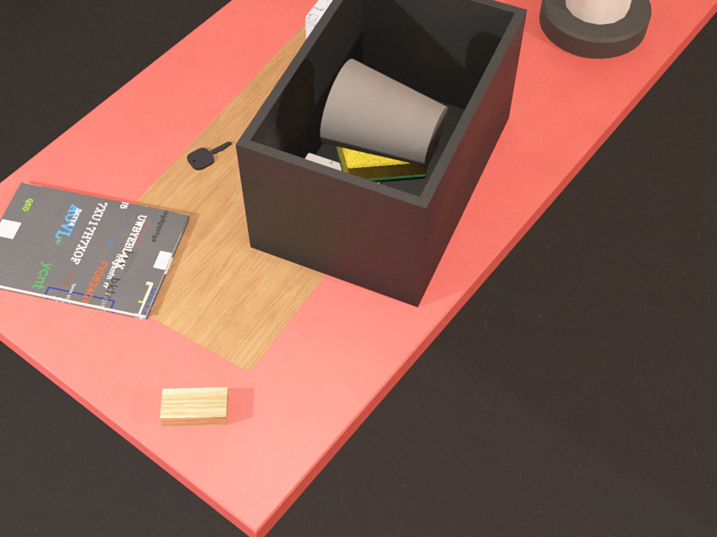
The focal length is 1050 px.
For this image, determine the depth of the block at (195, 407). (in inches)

roughly 40.4in

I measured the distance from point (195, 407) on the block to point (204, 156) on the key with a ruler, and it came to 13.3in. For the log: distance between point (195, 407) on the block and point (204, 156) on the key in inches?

13.3in

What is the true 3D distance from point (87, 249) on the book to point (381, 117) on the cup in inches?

roughly 14.3in

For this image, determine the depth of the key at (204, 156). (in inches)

roughly 48.4in

